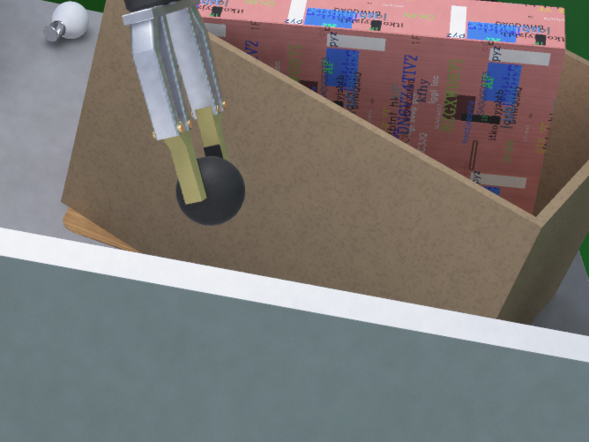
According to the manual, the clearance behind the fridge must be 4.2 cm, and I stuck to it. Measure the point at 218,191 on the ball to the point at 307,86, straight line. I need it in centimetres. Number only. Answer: 28.3
